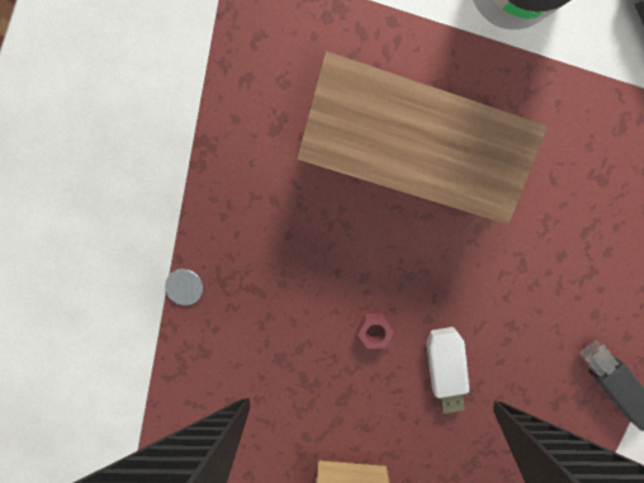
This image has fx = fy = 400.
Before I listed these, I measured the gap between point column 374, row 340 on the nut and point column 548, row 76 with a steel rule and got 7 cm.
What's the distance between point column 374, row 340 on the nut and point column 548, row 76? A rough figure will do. 7 cm
